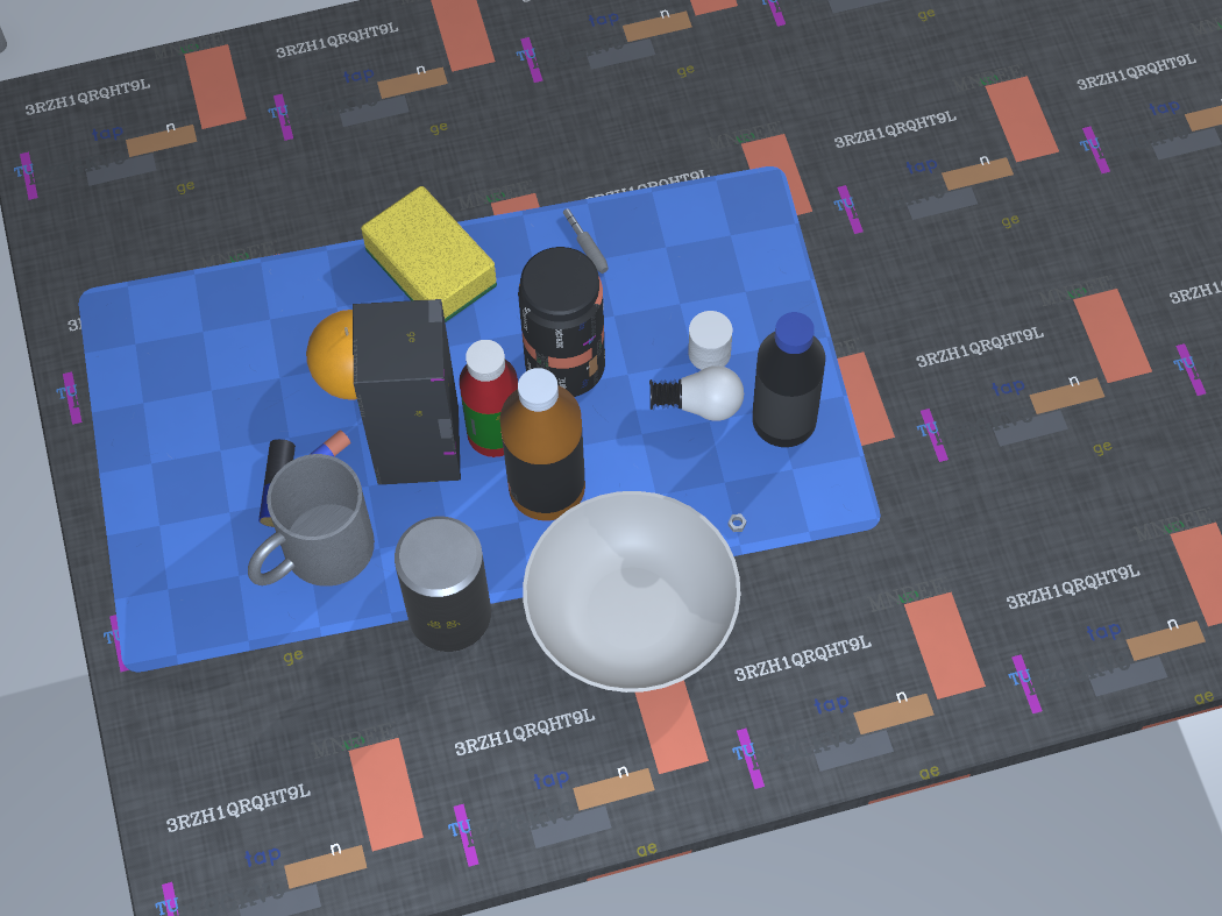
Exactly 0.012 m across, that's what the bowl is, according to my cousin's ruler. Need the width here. I think there's been a mix-up: it looks like 0.17 m, not 0.012 m.
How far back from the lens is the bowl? It's about 1.88 m away.
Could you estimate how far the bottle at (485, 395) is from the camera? Roughly 1.84 m from the viewpoint.
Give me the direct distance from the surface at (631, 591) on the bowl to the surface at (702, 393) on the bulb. That's roughly 0.17 m.
